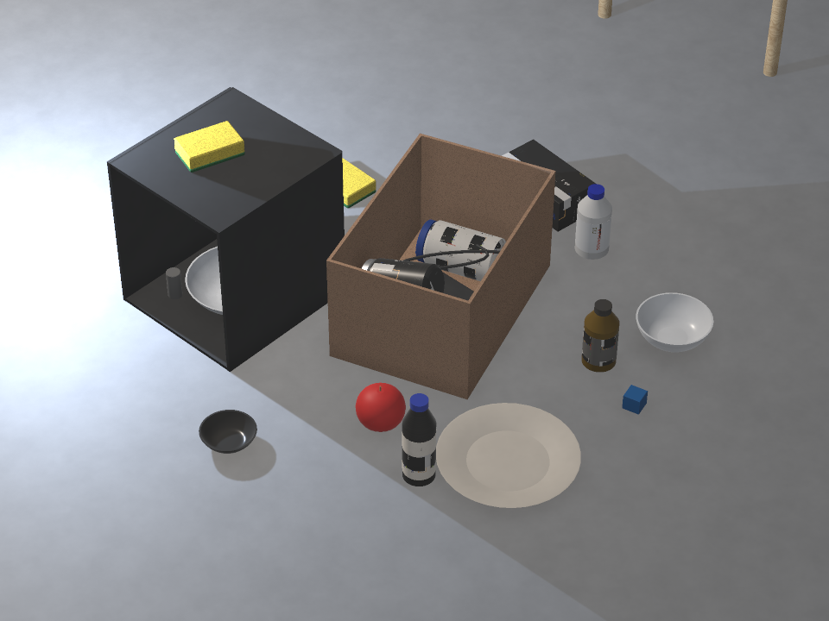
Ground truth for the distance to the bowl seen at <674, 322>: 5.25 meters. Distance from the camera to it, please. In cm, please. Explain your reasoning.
Distance from the camera: about 525.0 cm (from the question)
There's nothing to calculate: the depth is 525.0 cm.
